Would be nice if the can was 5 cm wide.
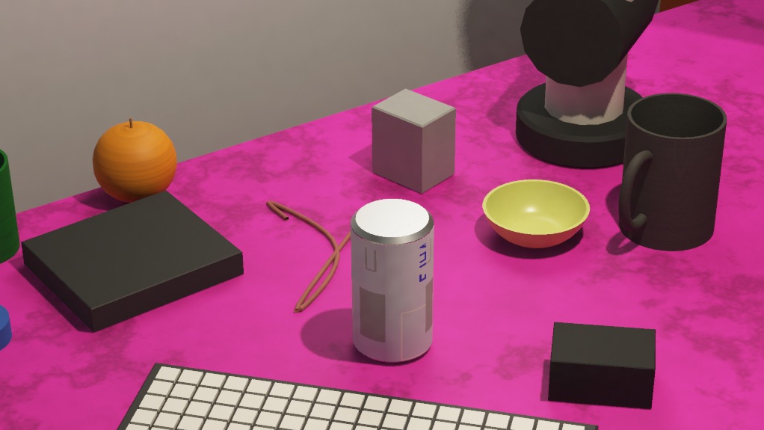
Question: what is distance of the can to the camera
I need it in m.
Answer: 1.36

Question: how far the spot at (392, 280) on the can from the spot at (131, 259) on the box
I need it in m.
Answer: 0.27

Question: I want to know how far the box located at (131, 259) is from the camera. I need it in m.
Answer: 1.51

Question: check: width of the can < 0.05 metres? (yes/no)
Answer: no

